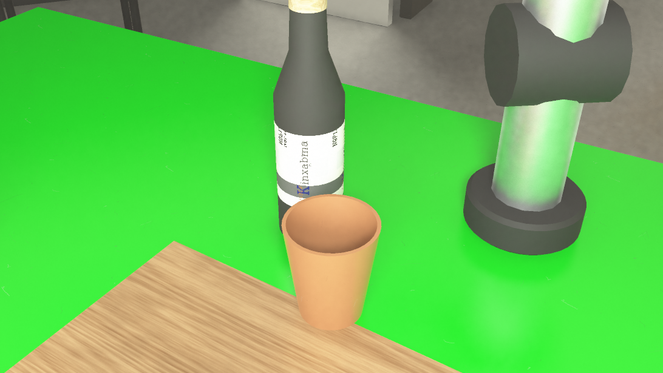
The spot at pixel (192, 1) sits 319 cm from the camera.
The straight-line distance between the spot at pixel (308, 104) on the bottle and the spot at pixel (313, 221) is 9.4 cm.
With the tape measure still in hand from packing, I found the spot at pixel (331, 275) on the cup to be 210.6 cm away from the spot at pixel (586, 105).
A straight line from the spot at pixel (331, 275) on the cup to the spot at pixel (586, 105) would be 210.6 cm long.
